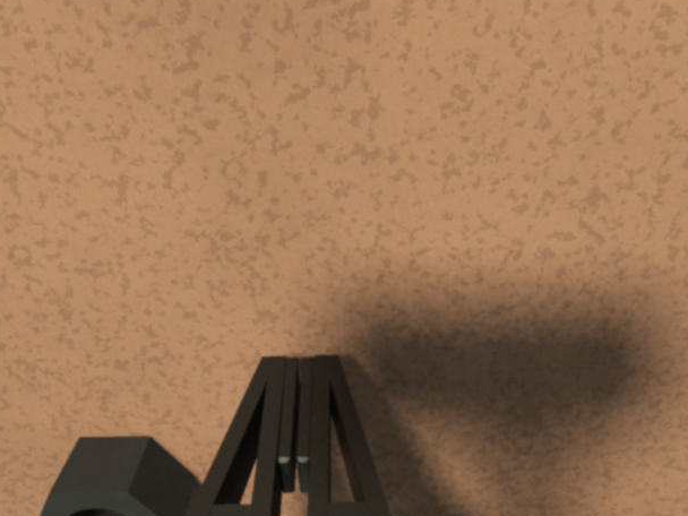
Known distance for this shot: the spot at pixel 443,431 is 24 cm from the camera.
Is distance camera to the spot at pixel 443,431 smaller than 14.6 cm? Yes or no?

No

